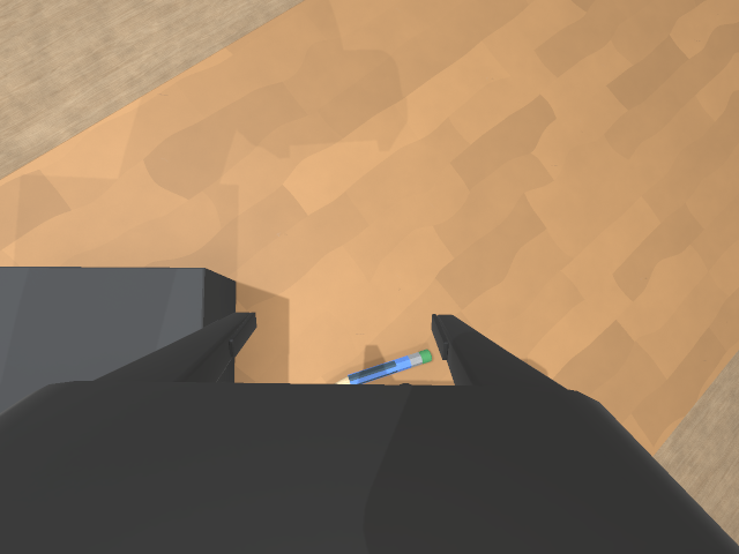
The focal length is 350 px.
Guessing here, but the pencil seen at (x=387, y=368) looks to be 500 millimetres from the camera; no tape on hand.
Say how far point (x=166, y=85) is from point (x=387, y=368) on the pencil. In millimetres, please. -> approx. 296 millimetres
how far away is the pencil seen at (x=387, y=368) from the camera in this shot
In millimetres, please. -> approx. 290 millimetres
